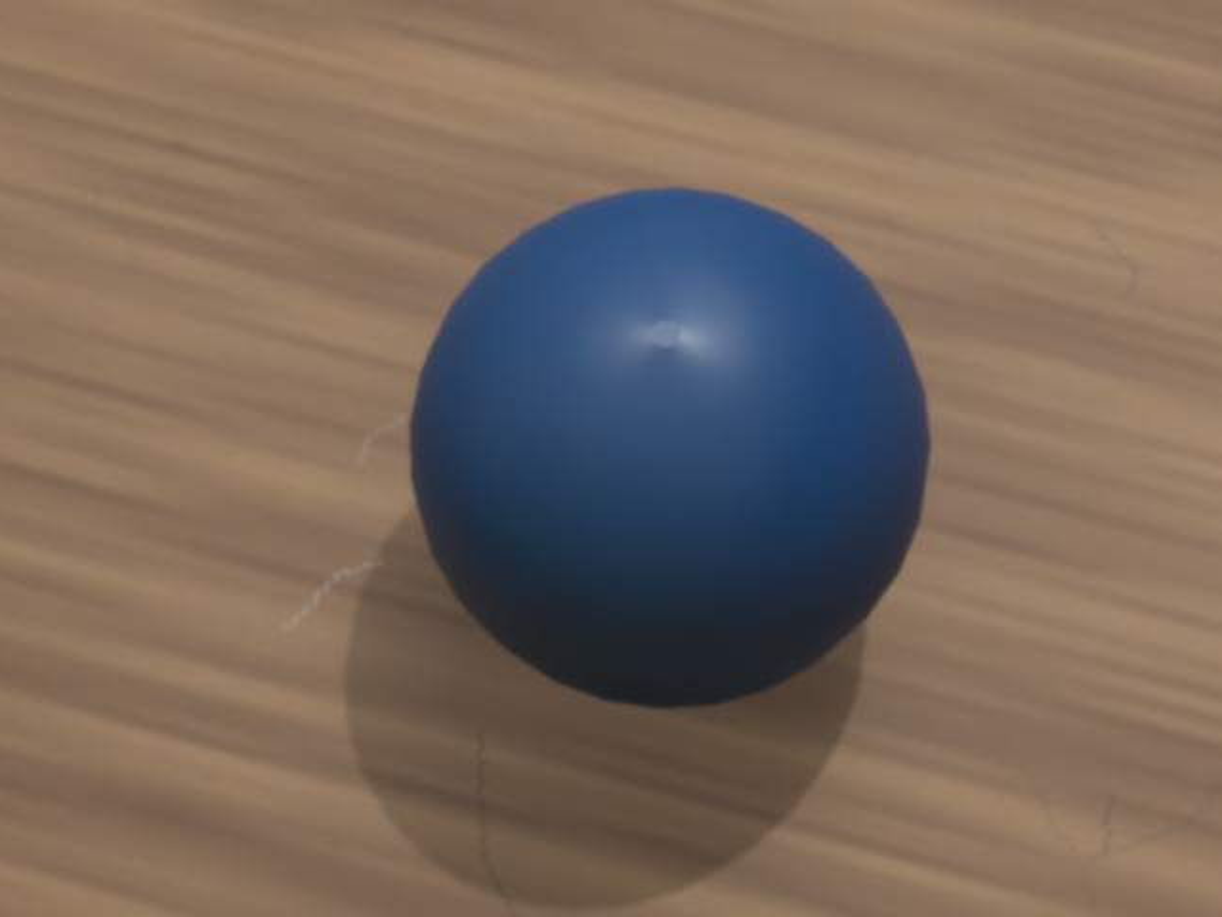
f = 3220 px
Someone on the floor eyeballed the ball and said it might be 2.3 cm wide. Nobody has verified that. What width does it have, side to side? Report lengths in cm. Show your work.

Distance from the camera ≈ 34.2 cm
Endpoints: (485, 262), (853, 630)
Span in pixels = sqrt((853 - 485)^2 + (630 - 262)^2) = 520 px
Physical span = distance from the camera * span in pixels / focal length = 34.2 * 520 / 3220 = 5.5 cm
